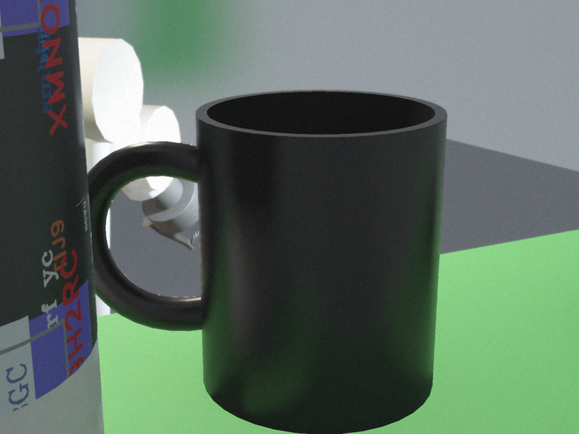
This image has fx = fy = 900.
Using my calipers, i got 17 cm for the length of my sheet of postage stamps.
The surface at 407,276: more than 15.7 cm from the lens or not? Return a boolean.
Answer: True
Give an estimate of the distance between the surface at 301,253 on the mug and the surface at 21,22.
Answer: Approximately 9.3 cm.
